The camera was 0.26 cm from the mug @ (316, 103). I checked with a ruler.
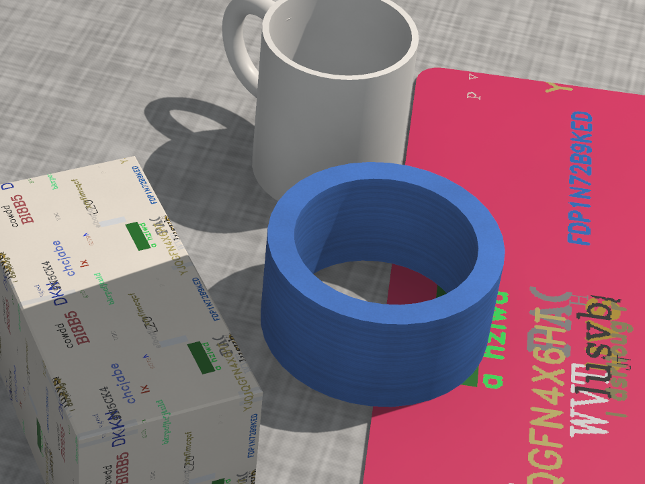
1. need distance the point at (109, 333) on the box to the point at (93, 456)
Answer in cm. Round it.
~5 cm
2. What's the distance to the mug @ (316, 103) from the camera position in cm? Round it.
About 80 cm, going by the photo. Is 0.26 cm a typo?
